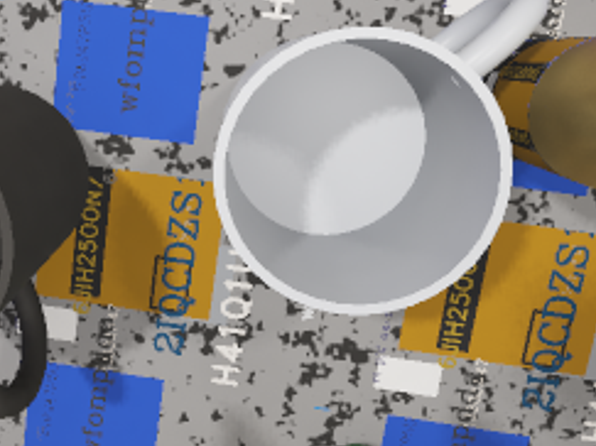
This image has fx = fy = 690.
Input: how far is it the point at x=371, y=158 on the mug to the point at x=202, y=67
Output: Estimated: 7.4 centimeters.
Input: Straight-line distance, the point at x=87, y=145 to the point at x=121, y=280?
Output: Close to 5.8 centimeters.
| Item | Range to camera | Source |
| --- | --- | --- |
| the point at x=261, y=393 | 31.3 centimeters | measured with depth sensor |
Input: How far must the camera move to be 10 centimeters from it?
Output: It works out to 21.3 centimeters.
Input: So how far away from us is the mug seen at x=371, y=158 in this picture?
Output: The camera is 28.7 centimeters from the mug seen at x=371, y=158.
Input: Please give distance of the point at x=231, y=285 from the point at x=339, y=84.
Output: Straight line: 9.6 centimeters.
